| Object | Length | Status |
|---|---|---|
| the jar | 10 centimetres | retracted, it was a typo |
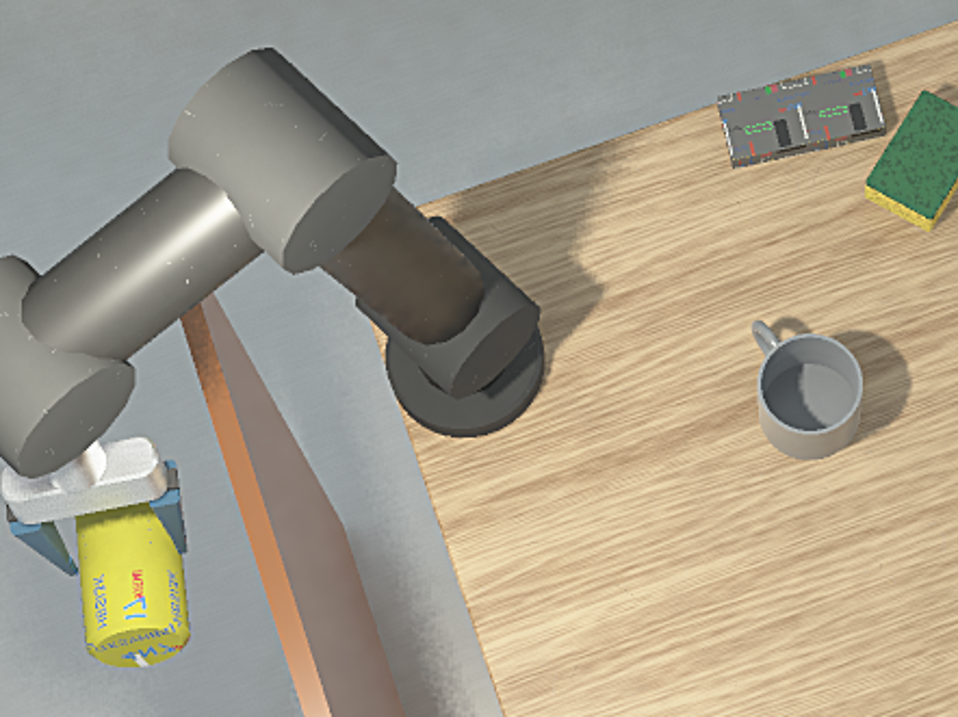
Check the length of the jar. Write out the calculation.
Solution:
Distance ≈ 222.2 cm
Edge pixels: (124, 508), (140, 665)
Apparent size = √((140 − 124)² + (665 − 508)²) = 158 px
Focal length ≈ 2950 px
Physical size = distance × apparent size ÷ focal length = 222.2 × 158 ÷ 2950 = 11.9 cm
